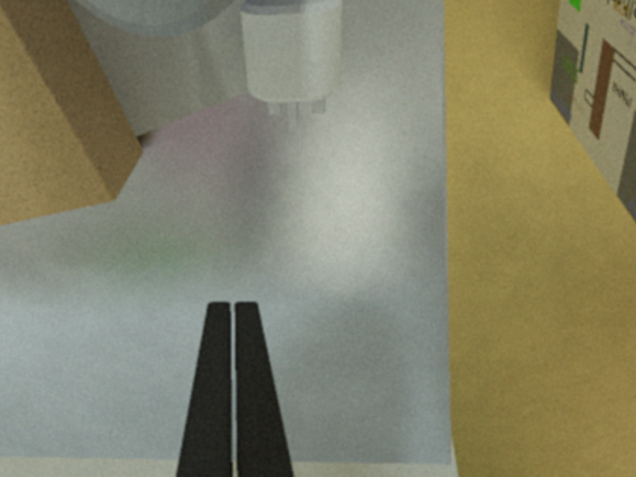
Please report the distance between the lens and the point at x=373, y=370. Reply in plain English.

Estimated at 41.4 centimetres.

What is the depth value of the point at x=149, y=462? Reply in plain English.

Estimated at 61.6 centimetres.

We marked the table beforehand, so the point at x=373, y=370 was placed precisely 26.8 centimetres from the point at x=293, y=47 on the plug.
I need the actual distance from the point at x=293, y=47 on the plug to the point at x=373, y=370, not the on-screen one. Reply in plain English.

Straight line: 26.8 centimetres.

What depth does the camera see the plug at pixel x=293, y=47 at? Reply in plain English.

It's 22.4 centimetres away.

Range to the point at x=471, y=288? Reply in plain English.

130.5 centimetres.

